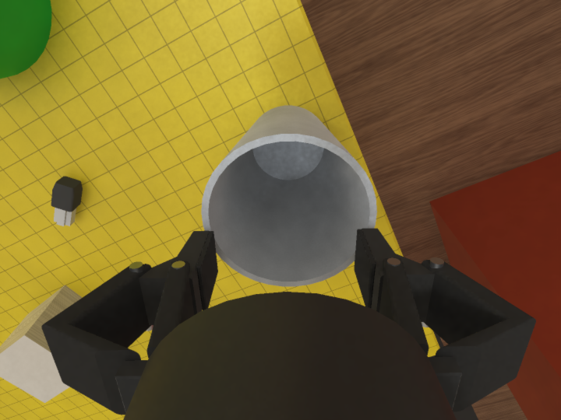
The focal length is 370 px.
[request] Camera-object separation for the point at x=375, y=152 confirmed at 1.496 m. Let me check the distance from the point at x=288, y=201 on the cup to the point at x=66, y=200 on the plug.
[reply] 0.198 m
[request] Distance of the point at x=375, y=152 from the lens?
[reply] 1.496 m
